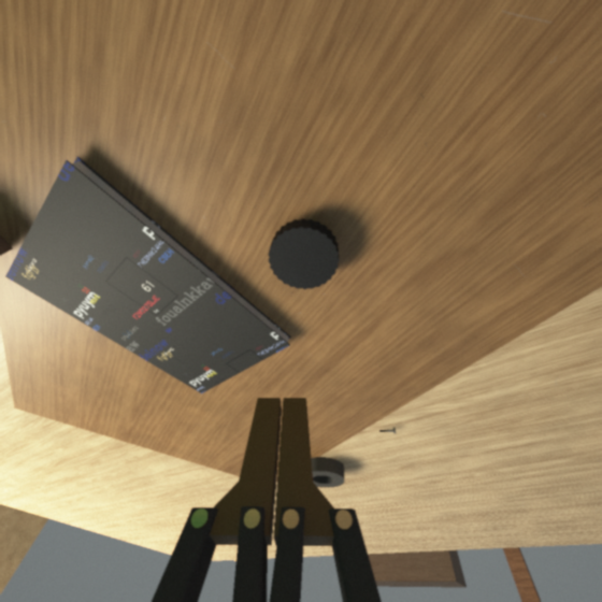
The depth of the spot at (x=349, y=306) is 23.1 centimeters.
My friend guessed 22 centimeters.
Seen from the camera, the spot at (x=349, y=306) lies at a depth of 23.1 centimeters.
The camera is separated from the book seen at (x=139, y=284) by 22.1 centimeters.
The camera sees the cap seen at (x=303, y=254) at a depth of 18.8 centimeters.
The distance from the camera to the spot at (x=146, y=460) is 47.7 centimeters.
